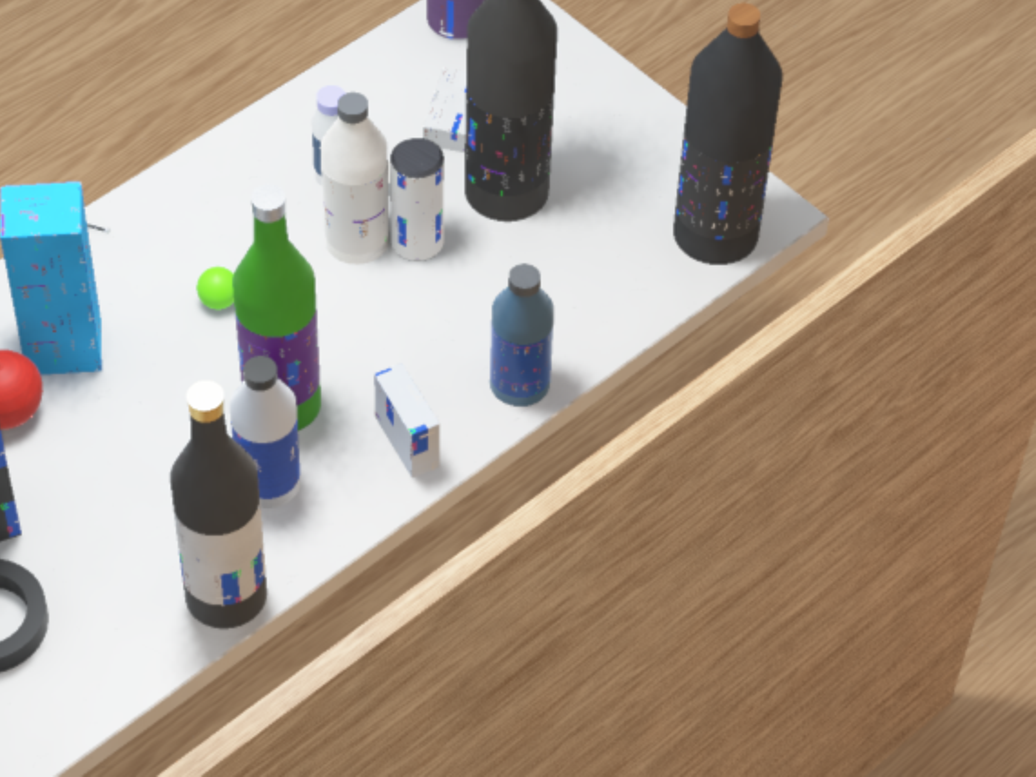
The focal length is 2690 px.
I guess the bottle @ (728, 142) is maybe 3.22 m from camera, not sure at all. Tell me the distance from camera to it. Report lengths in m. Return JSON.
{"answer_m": 2.58}

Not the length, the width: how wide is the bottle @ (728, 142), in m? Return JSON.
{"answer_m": 0.09}

